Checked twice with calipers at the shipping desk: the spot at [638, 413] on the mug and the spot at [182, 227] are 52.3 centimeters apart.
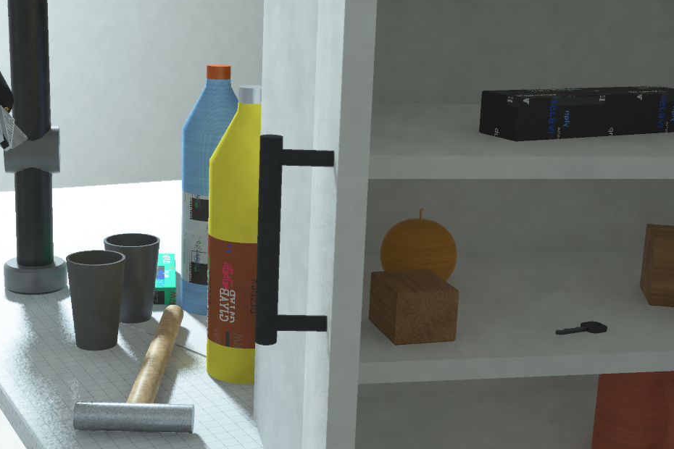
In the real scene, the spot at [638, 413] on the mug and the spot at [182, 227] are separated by 52.3 centimeters, point to point.
